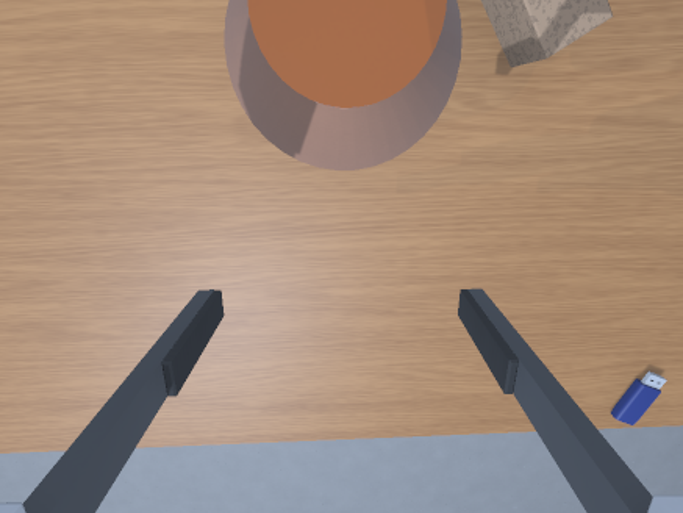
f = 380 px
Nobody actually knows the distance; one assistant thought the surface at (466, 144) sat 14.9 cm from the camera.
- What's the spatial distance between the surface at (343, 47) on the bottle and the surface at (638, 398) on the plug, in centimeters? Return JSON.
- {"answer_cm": 33.3}
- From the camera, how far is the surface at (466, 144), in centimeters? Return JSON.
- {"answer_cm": 21.8}
